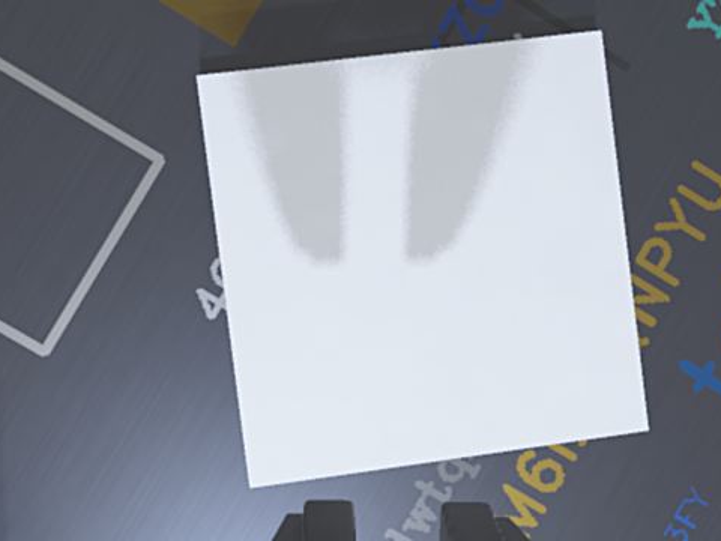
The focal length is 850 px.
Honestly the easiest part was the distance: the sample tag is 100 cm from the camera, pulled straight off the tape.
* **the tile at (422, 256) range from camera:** 20.2 cm
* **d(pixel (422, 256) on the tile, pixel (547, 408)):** 4.8 cm
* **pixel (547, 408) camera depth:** 20.6 cm
